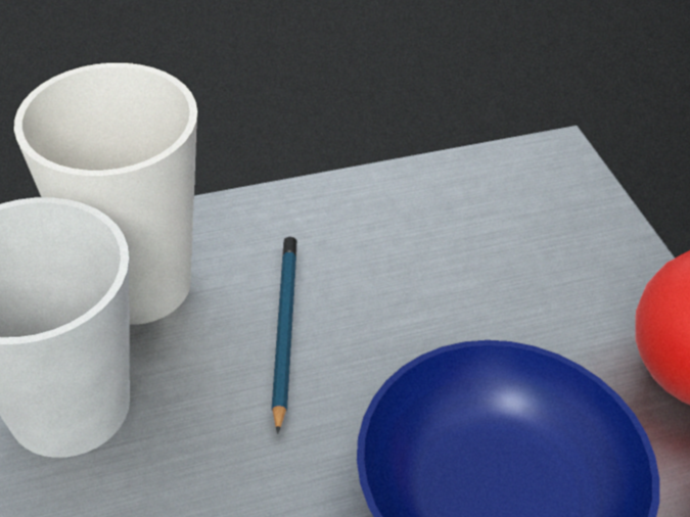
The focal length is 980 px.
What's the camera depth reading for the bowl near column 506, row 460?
Its depth is about 416 millimetres.
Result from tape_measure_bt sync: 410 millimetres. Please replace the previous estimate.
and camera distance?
It's 410 millimetres.
